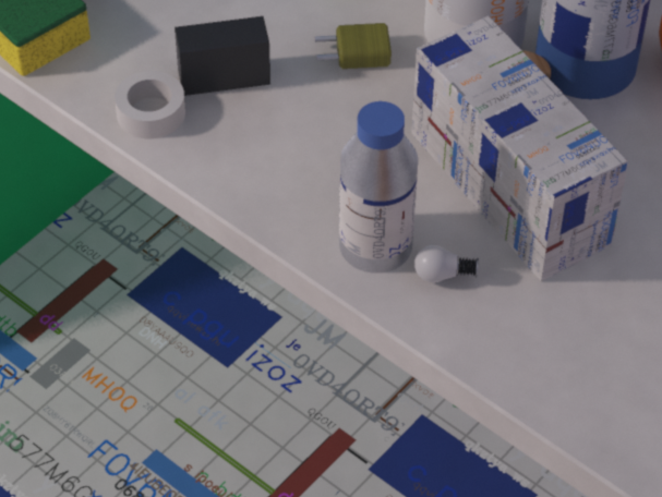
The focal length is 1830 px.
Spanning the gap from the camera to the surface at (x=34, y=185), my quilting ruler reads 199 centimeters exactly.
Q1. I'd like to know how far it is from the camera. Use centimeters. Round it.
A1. 199 centimeters.

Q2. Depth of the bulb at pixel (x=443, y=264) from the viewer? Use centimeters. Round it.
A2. That's 104 centimeters.

